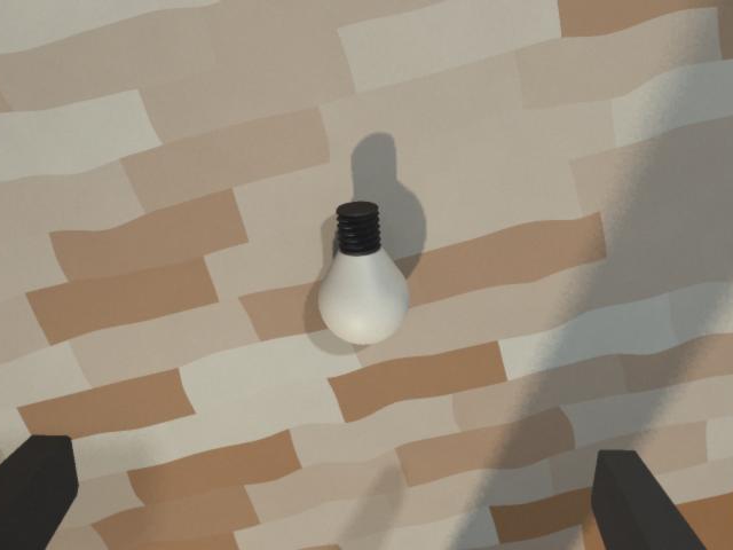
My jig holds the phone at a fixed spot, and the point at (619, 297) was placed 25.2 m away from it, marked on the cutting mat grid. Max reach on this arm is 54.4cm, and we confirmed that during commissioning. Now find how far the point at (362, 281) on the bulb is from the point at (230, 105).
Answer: 7cm
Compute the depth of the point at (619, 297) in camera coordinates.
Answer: About 25.2cm, going by the photo. Is 25.2 m a typo?
